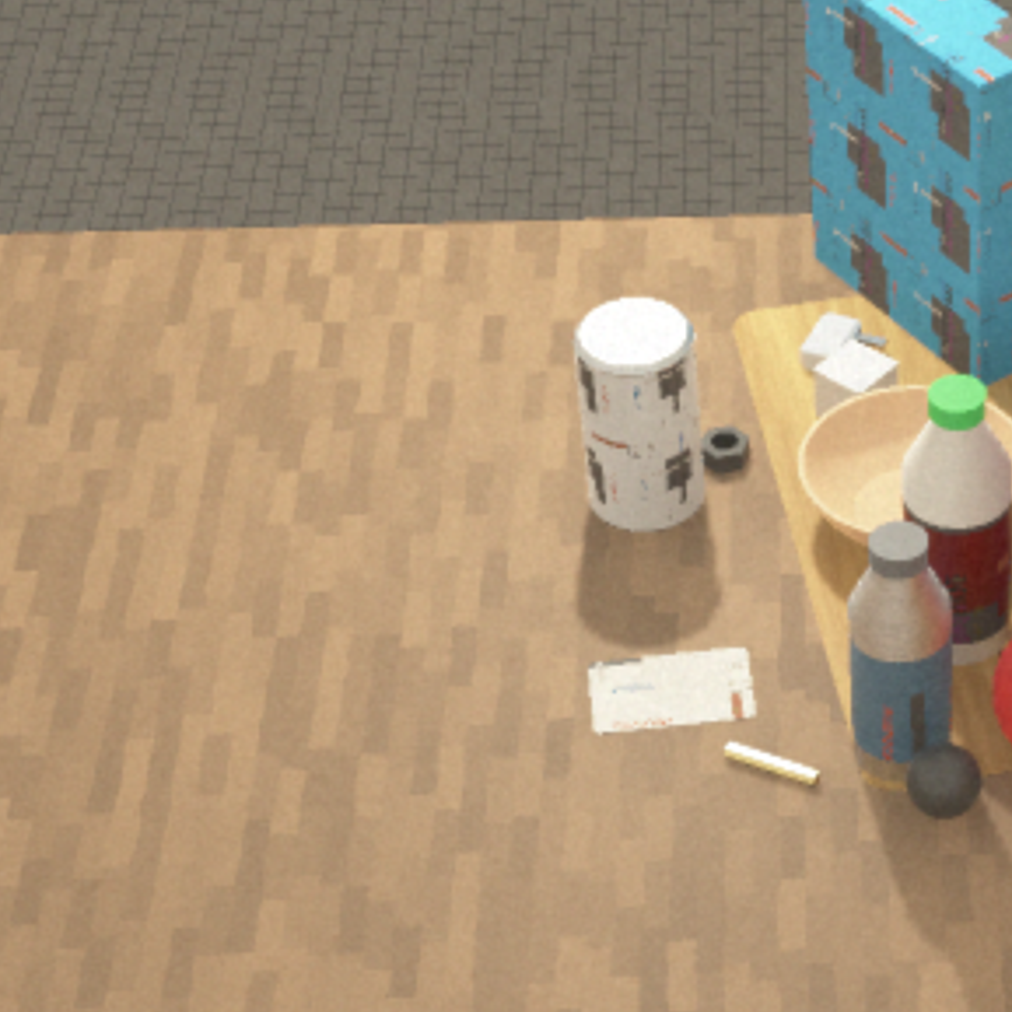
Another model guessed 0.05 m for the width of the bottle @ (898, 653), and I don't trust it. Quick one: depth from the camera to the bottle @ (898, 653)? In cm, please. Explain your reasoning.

Real span ~ 5.1 cm
Edges: (849, 651), (950, 651)
Span in pixels = 950 - 849 = 101 px
Focal length ~ 3360 px
Depth = focal length * real span / span in pixels = 3360 * 5.1 / 101 = 169.7 cm
